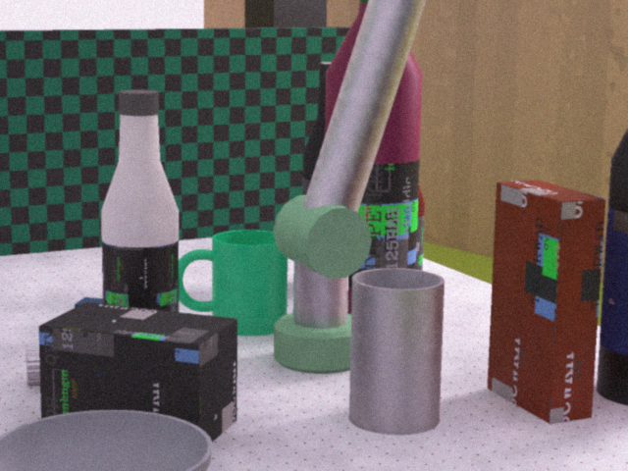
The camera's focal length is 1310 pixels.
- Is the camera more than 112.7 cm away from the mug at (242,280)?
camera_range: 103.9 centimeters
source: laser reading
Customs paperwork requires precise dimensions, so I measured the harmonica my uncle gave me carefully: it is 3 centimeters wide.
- no
